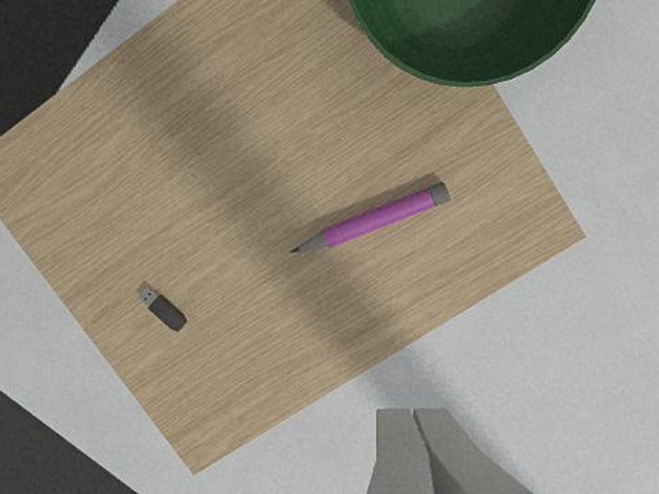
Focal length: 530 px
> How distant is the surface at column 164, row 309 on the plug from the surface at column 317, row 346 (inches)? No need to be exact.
5 inches
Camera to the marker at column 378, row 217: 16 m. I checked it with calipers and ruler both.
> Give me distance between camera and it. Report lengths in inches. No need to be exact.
I think there's been a mix-up: it looks like 16 inches, not 16 m.
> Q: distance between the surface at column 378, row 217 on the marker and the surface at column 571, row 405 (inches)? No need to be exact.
~9 inches
